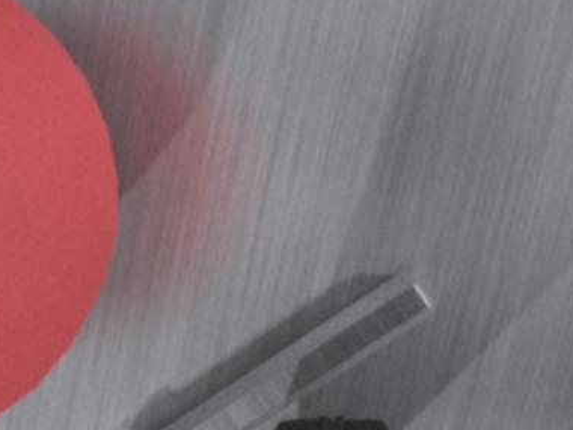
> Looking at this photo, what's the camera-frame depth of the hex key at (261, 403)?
About 10.5 cm.
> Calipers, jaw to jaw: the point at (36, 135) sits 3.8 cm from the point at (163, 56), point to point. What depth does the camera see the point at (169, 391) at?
About 11.3 cm.
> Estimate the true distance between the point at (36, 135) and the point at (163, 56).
3.8 cm.
